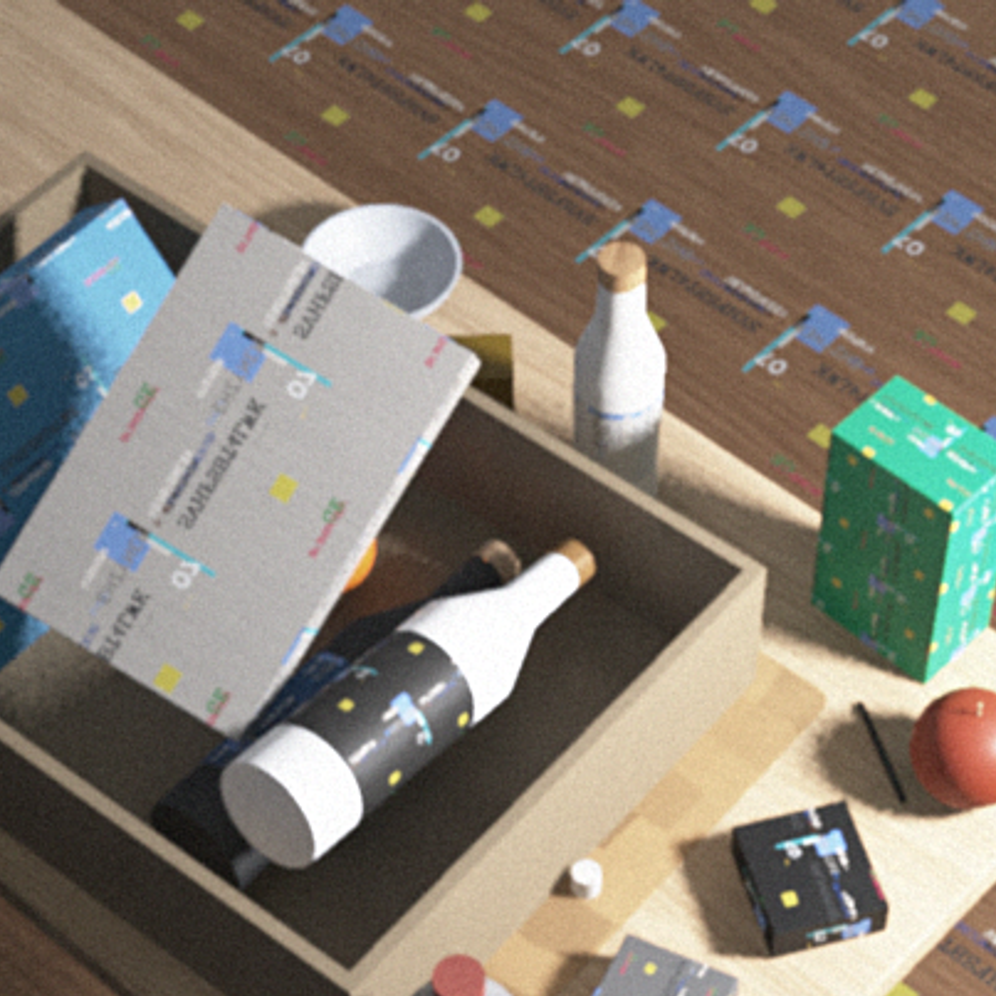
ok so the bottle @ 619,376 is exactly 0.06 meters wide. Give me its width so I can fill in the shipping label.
No need to estimate: it's 0.06 meters.
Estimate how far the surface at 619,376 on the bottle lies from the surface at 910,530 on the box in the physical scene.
It comes to 0.23 meters.
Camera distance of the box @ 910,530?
The depth is 2.05 meters.
